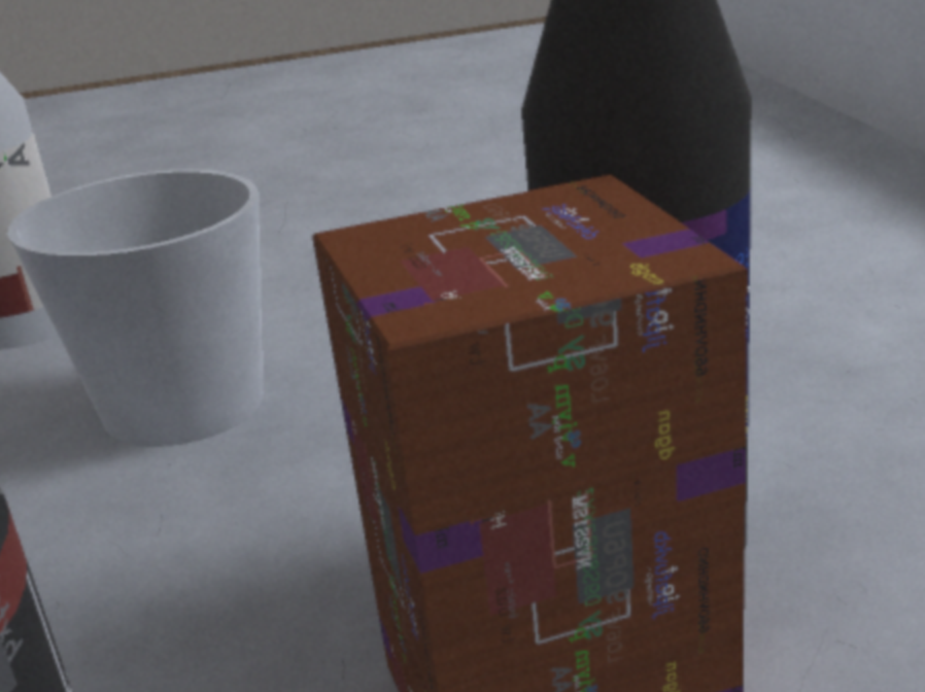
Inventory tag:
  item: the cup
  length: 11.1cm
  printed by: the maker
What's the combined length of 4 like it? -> 44.4cm
